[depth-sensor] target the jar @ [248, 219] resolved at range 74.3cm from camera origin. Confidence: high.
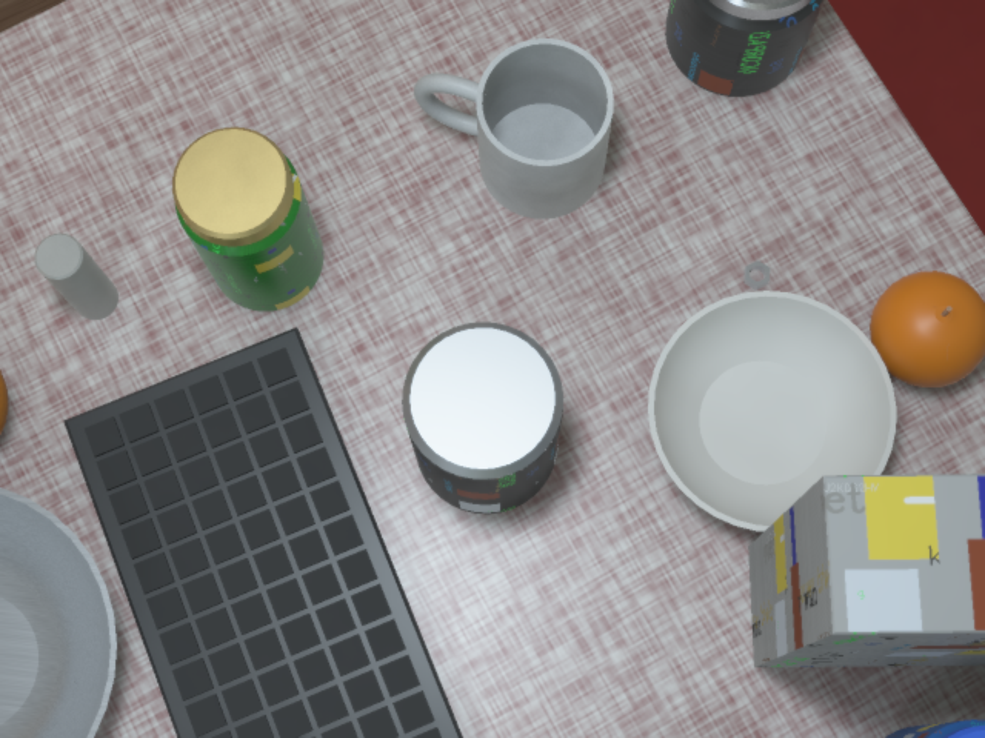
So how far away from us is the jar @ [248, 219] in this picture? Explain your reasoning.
Distance from the camera = 74.3 cm (given)
So the depth is 74.3 cm.
